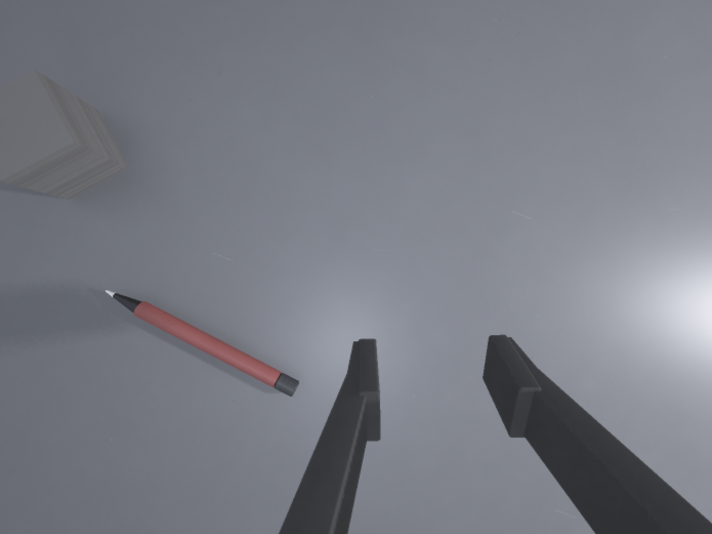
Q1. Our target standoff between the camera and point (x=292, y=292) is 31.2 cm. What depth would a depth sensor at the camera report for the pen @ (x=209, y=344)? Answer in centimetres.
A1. 21.9

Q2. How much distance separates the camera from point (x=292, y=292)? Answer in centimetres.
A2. 23.1

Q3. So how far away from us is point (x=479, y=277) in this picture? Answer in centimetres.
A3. 23.2

